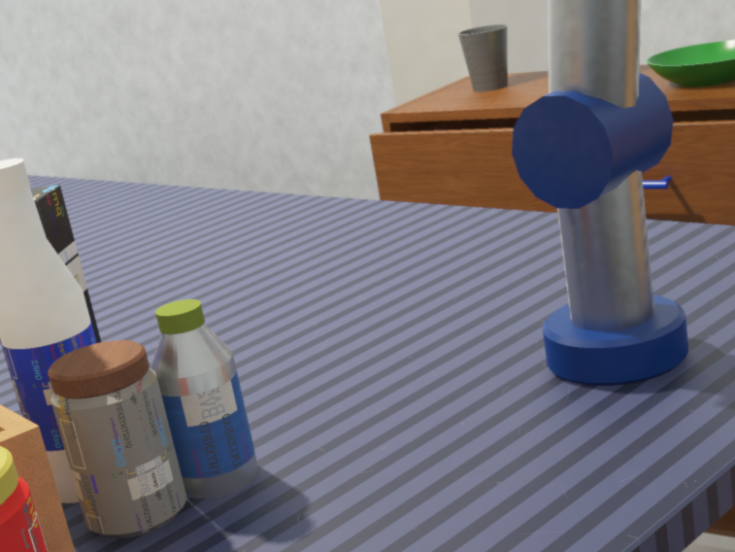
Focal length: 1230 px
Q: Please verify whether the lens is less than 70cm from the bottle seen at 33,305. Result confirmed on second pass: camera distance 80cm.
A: no
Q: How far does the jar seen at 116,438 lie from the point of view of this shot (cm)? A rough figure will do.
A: 75cm
